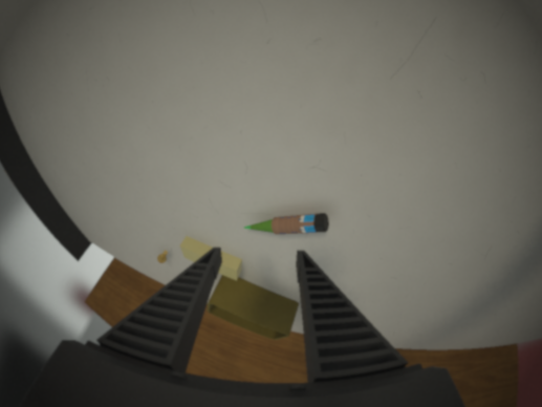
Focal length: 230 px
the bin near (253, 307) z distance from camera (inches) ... 12.8
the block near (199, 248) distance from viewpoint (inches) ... 11.9
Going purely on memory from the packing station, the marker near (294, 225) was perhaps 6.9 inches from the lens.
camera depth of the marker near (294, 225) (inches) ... 7.5
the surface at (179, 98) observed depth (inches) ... 6
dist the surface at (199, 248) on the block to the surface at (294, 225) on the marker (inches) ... 6.6
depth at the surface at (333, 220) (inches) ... 7.6
